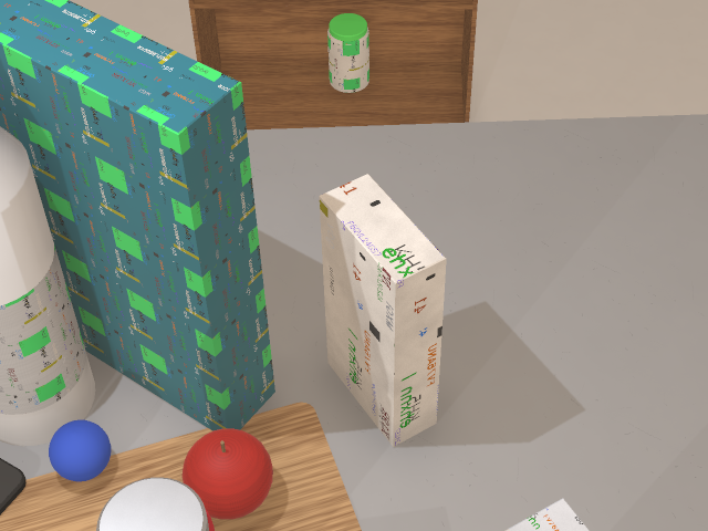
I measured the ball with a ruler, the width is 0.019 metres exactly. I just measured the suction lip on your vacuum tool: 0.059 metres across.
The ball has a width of 0.019 metres.
